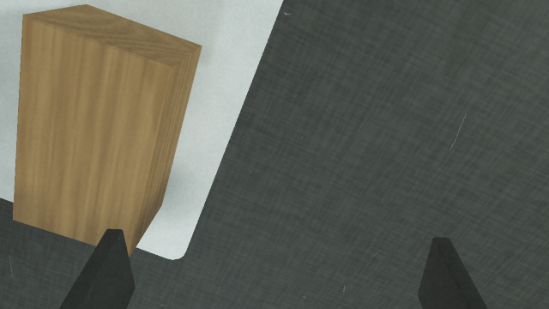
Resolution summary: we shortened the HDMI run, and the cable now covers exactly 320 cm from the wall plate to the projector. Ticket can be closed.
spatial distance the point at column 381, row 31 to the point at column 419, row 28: 1.6 cm
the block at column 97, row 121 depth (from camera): 15.1 cm
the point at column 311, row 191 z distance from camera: 21.1 cm
